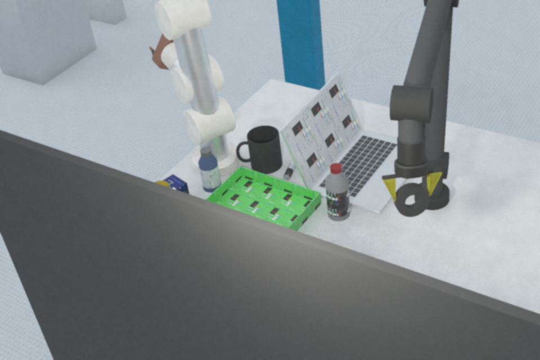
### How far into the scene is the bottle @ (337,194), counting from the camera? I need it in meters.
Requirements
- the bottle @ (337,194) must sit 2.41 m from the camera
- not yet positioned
2.01 m

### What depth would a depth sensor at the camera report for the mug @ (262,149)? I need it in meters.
2.2 m

